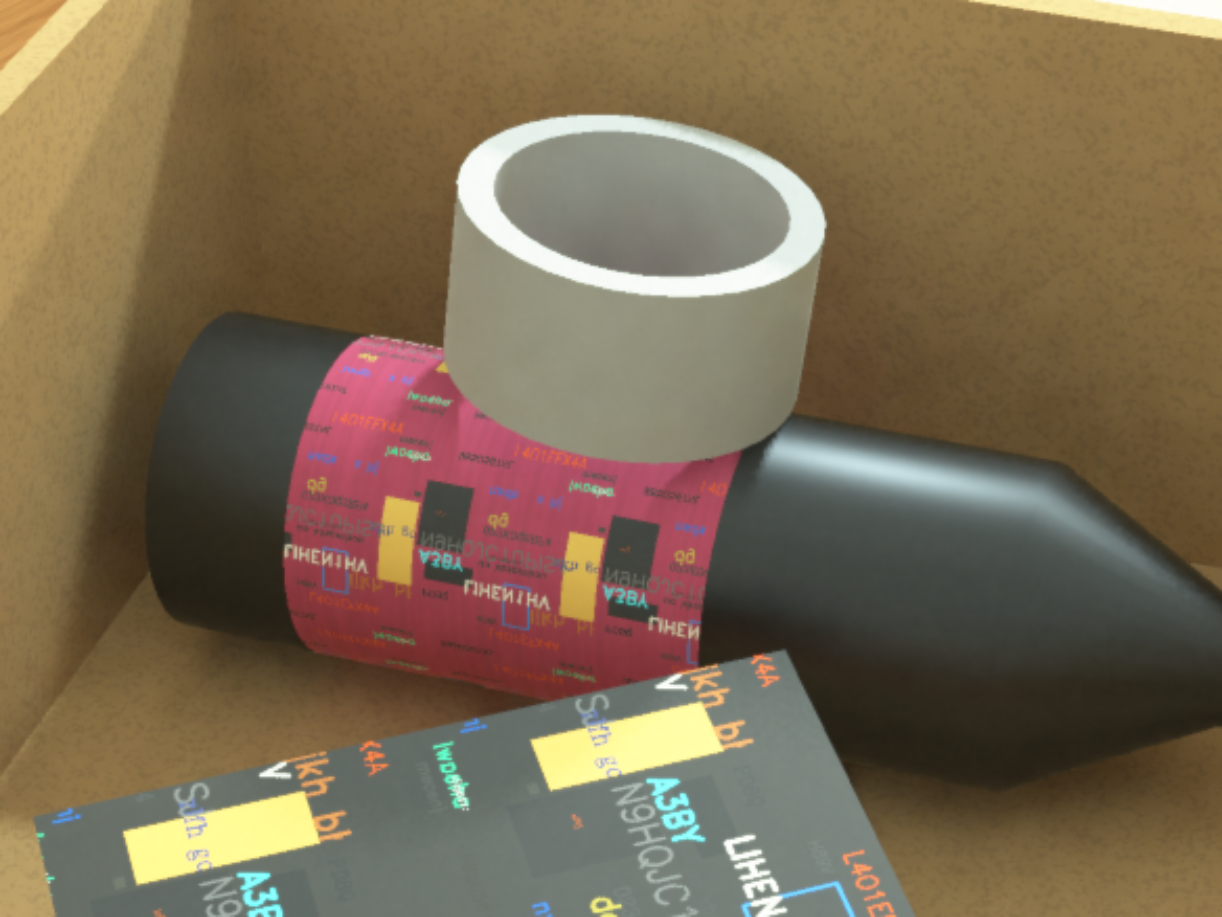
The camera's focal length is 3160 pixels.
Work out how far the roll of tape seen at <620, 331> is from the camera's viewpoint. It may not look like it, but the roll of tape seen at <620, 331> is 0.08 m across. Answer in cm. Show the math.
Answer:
Physical size ≈ 8.0 cm (your figure)
Edges: (450, 263), (810, 315)
Size in the image = sqrt((810 - 450)^2 + (315 - 263)^2) = 364 px
Depth = focal length * physical size / size in the image = 3160 * 8.0 / 364 = 69.5 cm
